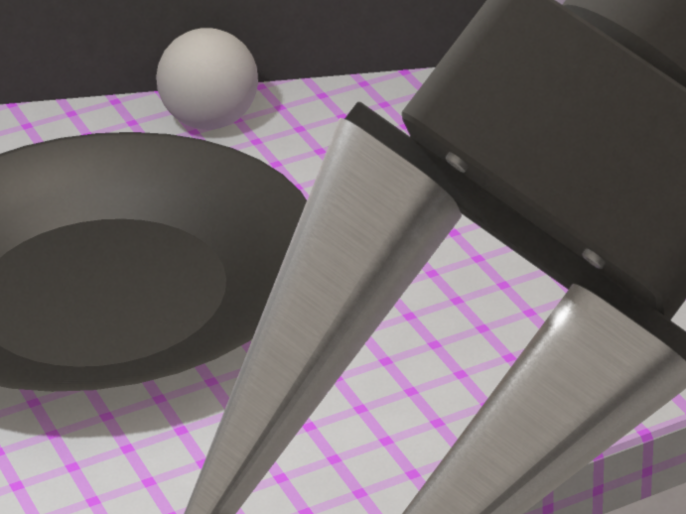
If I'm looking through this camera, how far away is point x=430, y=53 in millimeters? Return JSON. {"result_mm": 975}
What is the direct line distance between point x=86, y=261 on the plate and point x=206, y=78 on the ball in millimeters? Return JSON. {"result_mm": 103}
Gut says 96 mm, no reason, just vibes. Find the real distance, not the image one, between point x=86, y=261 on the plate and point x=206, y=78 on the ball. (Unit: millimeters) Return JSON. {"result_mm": 103}
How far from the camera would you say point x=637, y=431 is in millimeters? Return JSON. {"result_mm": 769}
